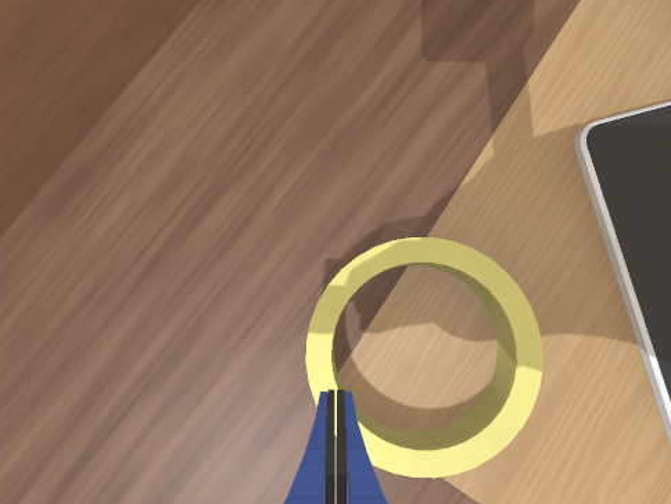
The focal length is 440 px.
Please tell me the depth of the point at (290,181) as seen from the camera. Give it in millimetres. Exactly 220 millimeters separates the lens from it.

220 millimeters

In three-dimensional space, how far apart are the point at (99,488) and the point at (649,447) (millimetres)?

approx. 257 millimeters

